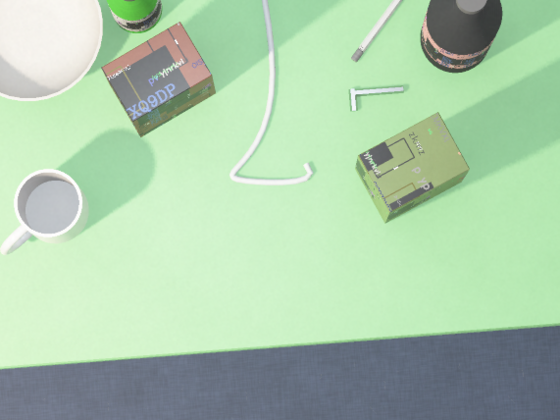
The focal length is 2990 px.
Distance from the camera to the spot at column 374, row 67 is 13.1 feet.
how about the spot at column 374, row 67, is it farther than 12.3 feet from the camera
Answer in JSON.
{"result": true}
